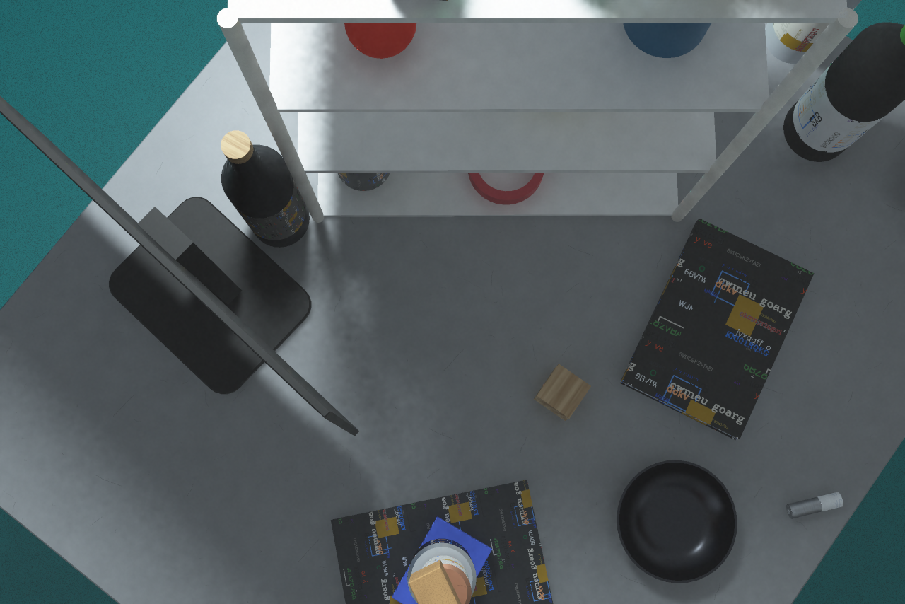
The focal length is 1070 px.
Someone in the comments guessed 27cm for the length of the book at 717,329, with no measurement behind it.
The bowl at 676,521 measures 14cm across.
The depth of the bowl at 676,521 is 131cm.
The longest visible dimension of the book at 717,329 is 23cm.
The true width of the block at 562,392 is 5cm.
